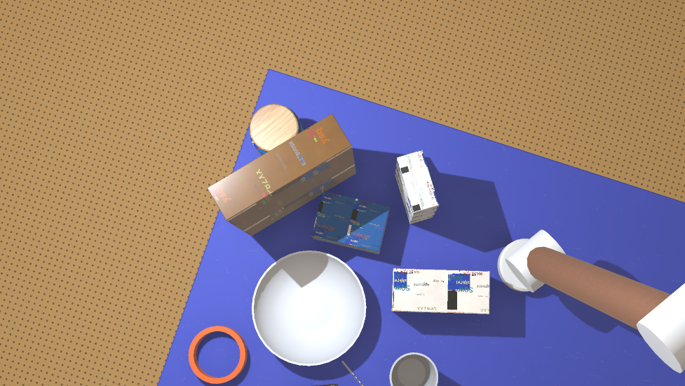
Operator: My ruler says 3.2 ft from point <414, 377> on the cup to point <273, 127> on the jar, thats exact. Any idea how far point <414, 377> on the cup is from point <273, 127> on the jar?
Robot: 3.2 ft.
